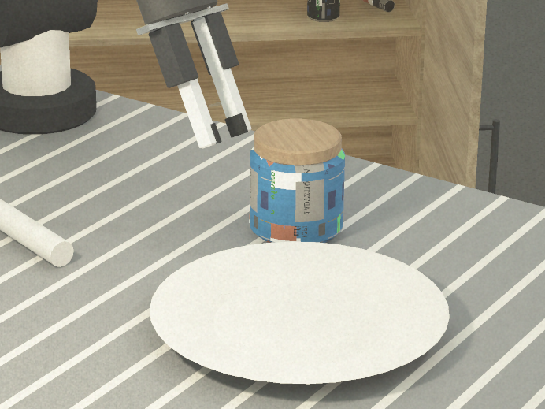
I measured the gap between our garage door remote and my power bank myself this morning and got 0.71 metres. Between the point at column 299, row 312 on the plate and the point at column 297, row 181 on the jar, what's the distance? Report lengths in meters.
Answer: 0.14 metres
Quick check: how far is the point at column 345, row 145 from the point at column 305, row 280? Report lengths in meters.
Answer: Around 1.53 metres.
